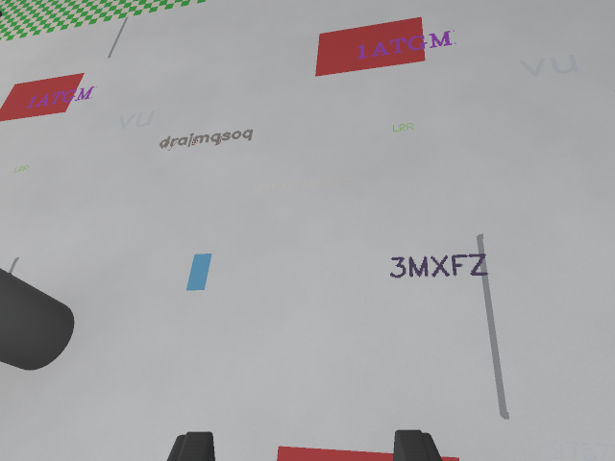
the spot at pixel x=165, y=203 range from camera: 23.6 centimetres
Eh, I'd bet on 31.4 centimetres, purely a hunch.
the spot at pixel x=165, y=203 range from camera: 23.6 centimetres
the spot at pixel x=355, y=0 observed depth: 28.9 centimetres
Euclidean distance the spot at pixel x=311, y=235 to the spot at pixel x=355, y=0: 17.4 centimetres
